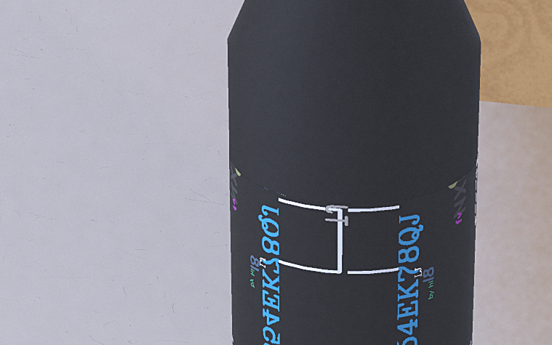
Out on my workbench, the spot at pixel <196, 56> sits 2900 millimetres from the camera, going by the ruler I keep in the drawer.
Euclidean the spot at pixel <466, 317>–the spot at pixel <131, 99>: 2147 millimetres.
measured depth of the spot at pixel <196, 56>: 2900 millimetres.
